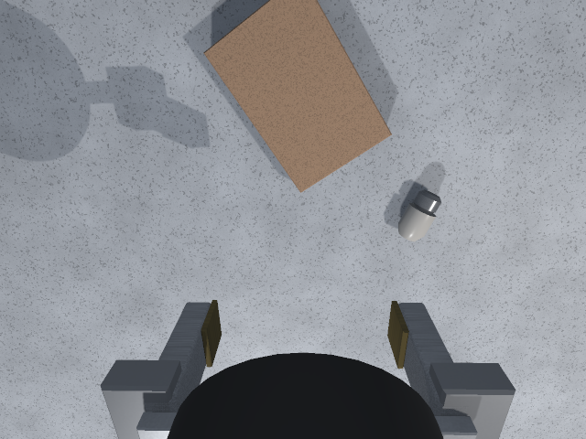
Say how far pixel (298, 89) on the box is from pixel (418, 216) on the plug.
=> My estimate is 12.7 cm.
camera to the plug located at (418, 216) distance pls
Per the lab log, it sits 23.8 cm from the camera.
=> No need to estimate: it's 23.8 cm.
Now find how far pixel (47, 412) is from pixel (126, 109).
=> It comes to 31.5 cm.
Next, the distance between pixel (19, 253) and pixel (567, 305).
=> Straight line: 45 cm.
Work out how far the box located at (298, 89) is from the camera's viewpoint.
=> That's 20.7 cm.
